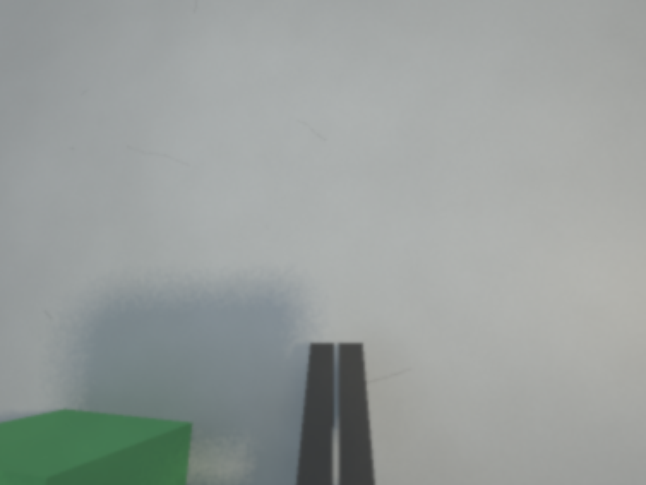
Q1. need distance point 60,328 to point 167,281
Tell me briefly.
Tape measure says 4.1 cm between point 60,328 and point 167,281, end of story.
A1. It comes to 4.1 cm.

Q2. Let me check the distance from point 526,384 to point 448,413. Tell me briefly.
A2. Straight line: 2.1 cm.

